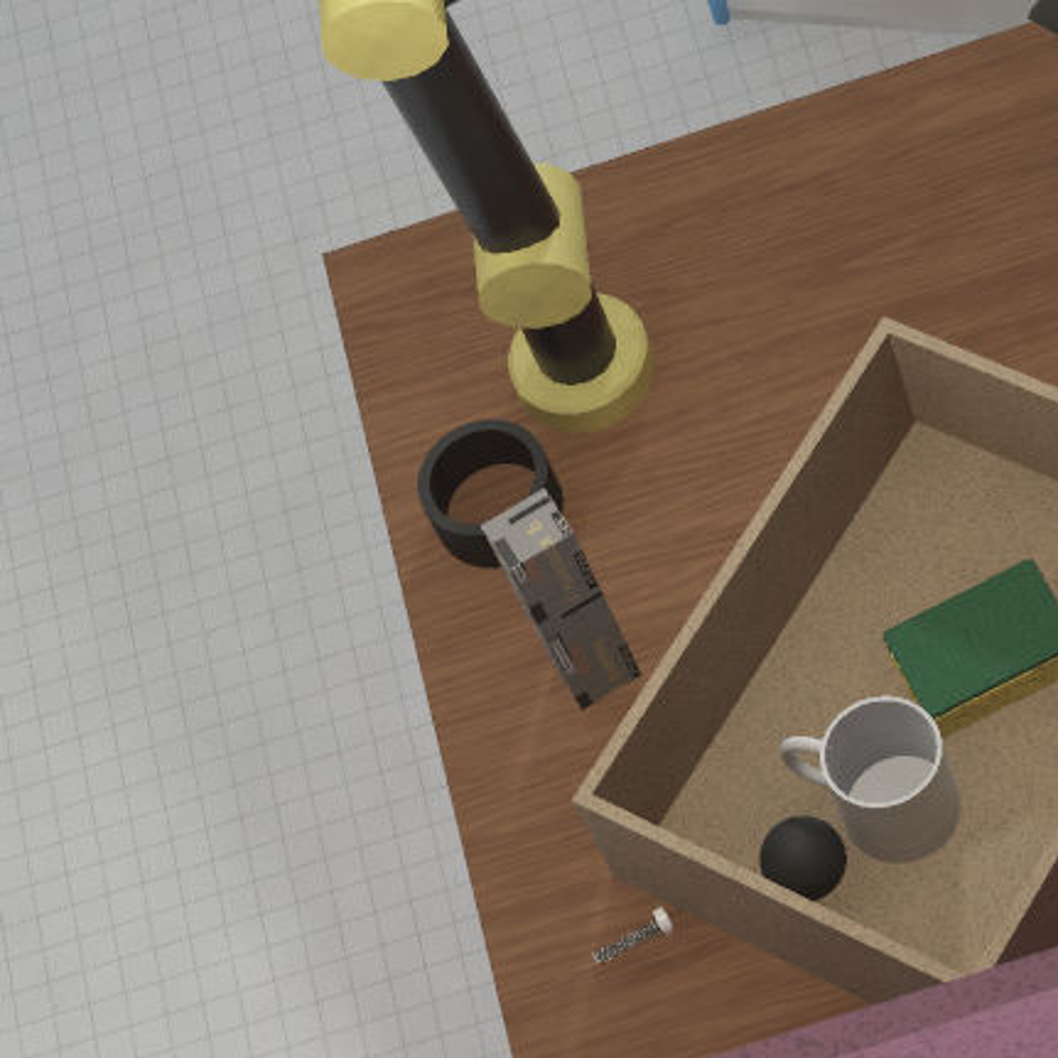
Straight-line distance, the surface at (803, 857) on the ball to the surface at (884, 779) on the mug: 0.1 meters.
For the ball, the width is 0.06 meters.
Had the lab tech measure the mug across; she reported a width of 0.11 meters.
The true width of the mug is 0.11 meters.
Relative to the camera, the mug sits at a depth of 2.51 meters.
